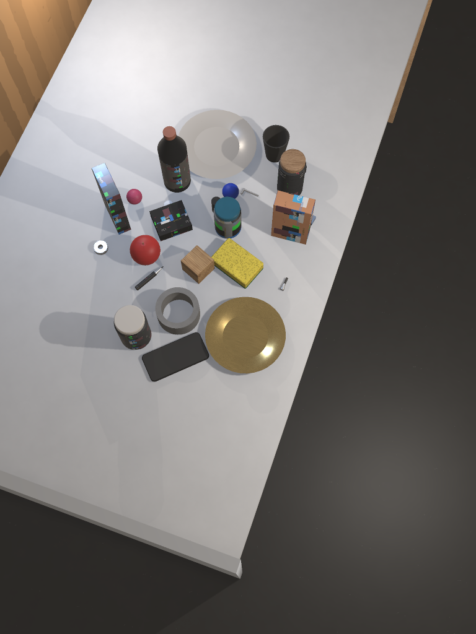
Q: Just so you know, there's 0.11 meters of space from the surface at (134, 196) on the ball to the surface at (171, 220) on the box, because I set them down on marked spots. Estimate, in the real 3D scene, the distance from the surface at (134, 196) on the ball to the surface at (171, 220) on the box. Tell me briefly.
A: 0.11 meters, as you mentioned.
